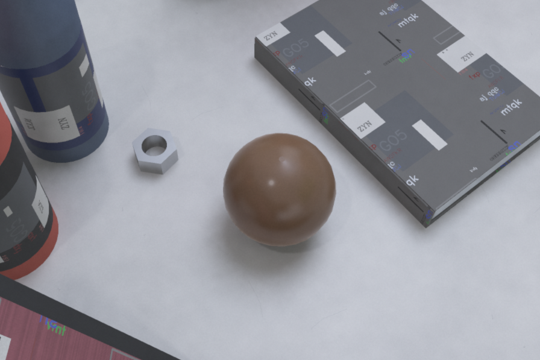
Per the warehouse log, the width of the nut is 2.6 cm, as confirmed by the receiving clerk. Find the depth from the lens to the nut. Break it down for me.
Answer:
Real size = 2.6 cm (given)
Edge pixels: (136, 157), (175, 144)
Apparent size = √((175 - 136)² + (157 - 144)²) = 41 px
Focal length ≈ 700 px
Distance from the camera = focal length · real size / apparent size = 700 · 2.6 / 41 = 44.4 cm
